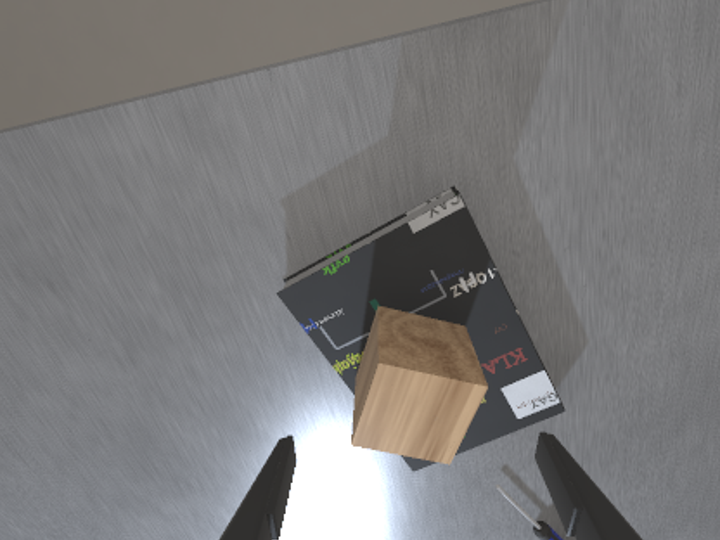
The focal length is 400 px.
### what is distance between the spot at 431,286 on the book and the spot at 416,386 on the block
6.6 cm

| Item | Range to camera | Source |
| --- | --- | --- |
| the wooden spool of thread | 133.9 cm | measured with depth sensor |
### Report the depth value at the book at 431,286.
24.3 cm

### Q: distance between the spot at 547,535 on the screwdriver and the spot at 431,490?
11.3 cm

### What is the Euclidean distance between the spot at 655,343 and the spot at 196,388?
33.8 cm

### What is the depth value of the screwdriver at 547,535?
34.6 cm

